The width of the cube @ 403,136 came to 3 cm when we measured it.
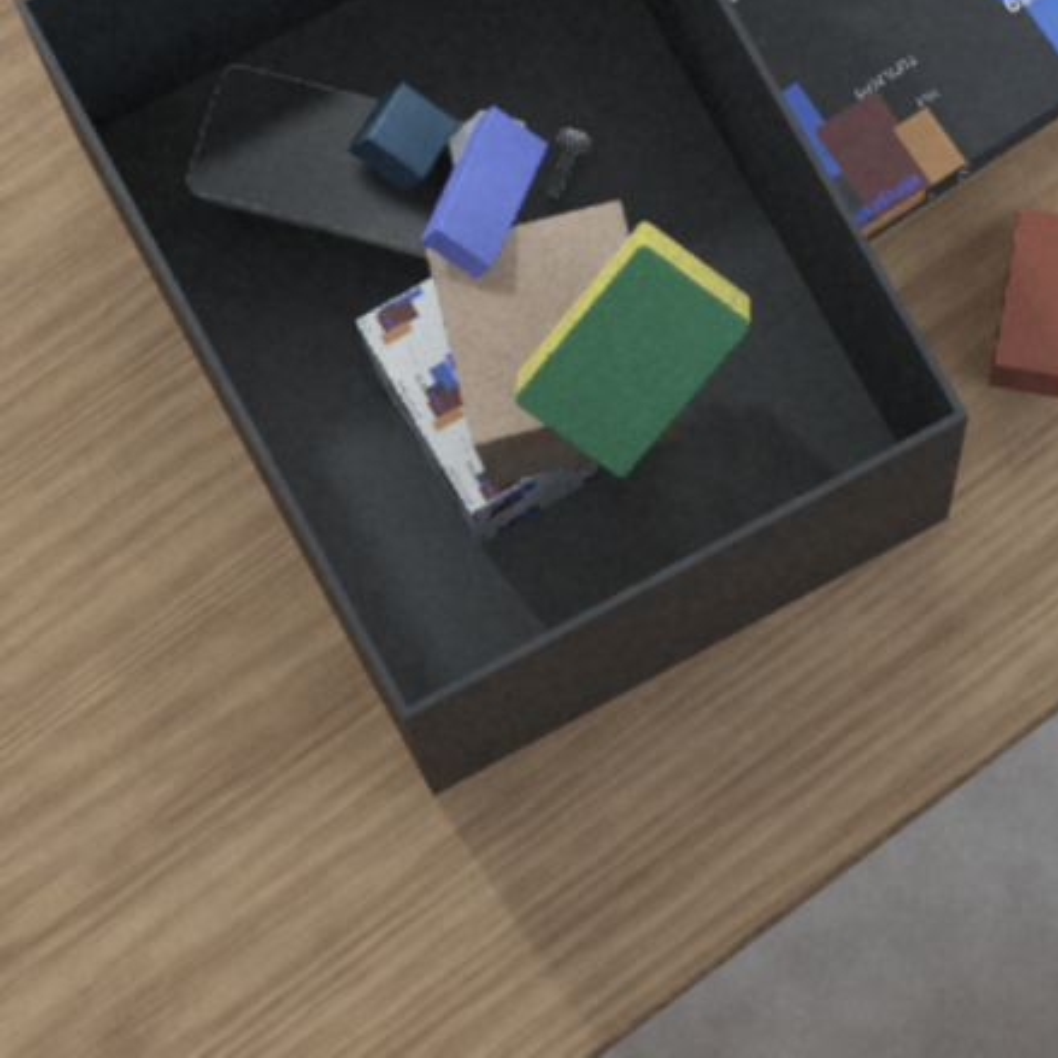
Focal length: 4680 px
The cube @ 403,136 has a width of 3 cm.
